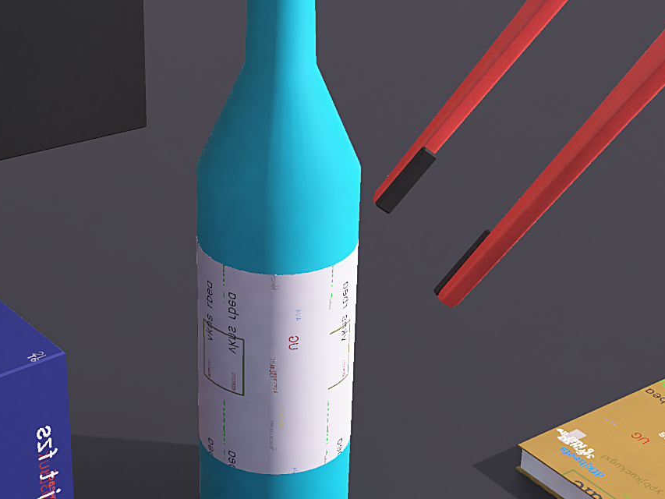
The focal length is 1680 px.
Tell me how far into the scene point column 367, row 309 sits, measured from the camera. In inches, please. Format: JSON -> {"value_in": 40.6}
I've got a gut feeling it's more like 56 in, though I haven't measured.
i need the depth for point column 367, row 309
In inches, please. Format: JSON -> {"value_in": 40.6}
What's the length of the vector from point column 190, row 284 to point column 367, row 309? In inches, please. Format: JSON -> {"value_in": 4.5}
